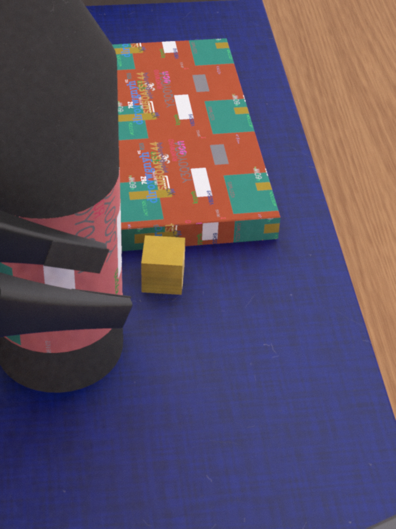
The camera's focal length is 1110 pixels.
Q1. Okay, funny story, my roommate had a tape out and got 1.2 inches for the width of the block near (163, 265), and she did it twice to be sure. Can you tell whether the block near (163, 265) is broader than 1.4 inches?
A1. No.

